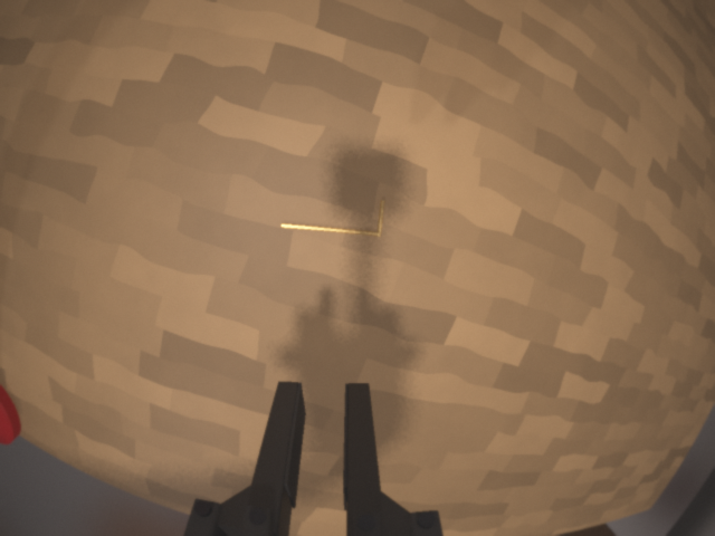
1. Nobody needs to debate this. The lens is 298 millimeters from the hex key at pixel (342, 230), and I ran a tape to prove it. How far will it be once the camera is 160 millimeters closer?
138 millimeters
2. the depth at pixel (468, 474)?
around 376 millimeters
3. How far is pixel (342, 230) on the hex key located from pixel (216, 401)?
around 210 millimeters
